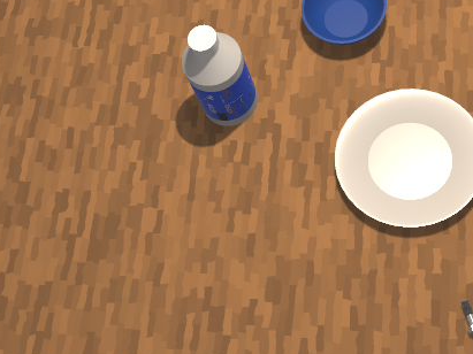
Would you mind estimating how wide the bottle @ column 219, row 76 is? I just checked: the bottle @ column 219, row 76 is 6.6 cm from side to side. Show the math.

Physical size = 6.6 cm (given)
Answer: 6.6 cm
